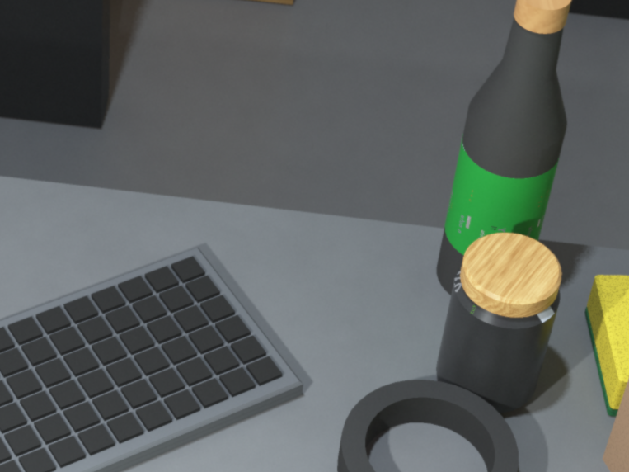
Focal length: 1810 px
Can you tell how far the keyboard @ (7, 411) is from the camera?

About 1.056 metres.

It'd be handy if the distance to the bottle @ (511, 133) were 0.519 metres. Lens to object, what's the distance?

About 1.072 metres.

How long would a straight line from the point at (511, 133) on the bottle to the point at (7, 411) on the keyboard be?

About 0.338 metres.

